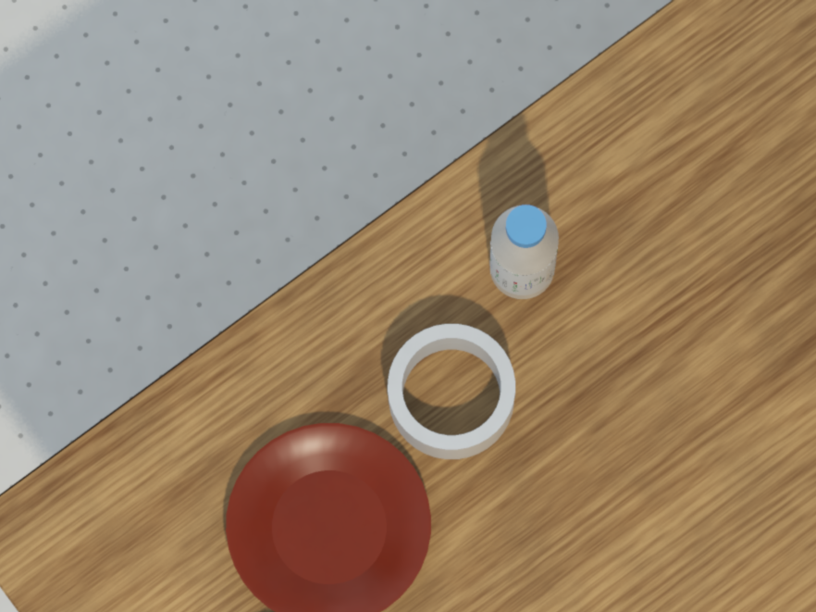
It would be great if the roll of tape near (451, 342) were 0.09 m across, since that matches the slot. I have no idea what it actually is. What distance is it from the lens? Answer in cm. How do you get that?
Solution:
Real span: about 9.7 cm
Edges: (388, 391), (514, 391)
Span in pixels = 514 - 388 = 126 px
Focal length: about 3640 px
Depth = focal length * real span / span in pixels = 3640 * 9.7 / 126 = 280.2 cm
